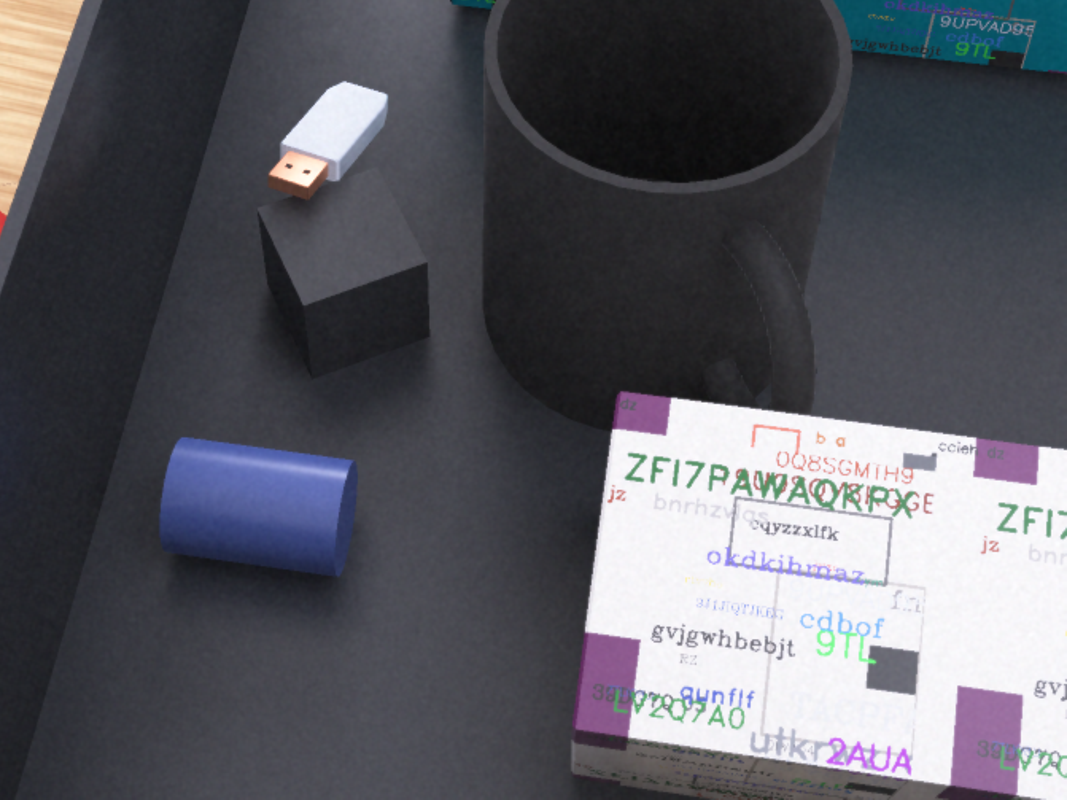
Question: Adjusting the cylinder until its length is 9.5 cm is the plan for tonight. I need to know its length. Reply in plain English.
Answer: Around 4.8 cm, longest side.

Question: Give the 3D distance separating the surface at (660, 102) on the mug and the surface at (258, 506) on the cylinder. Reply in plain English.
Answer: Around 15.8 cm, point to point.

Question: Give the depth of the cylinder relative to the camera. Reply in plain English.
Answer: The cylinder sits about 51.4 cm away.

